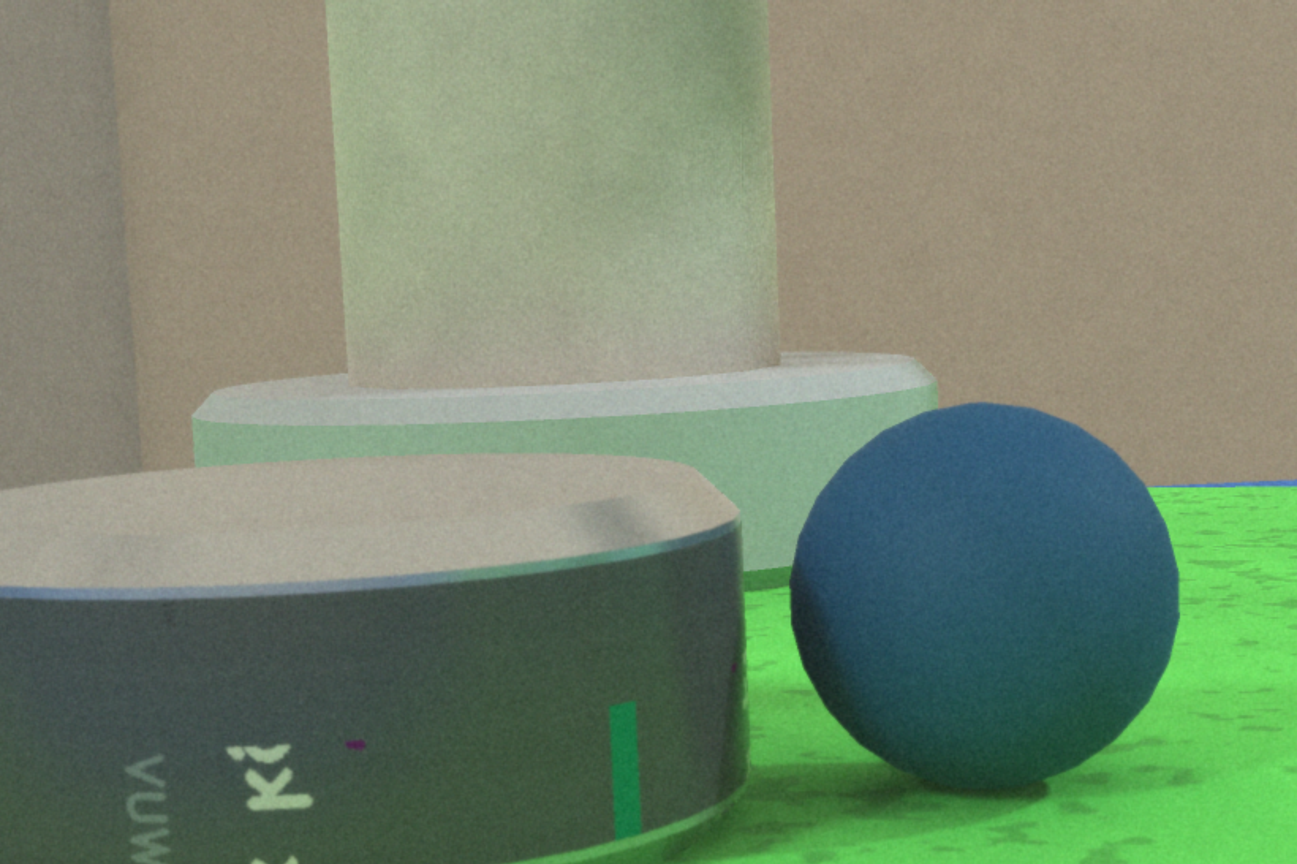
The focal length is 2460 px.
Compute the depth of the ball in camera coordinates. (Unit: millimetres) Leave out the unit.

236

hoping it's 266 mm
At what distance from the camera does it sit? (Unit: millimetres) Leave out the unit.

236

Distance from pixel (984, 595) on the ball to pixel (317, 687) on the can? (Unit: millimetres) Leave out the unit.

68

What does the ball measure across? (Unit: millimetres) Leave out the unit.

39

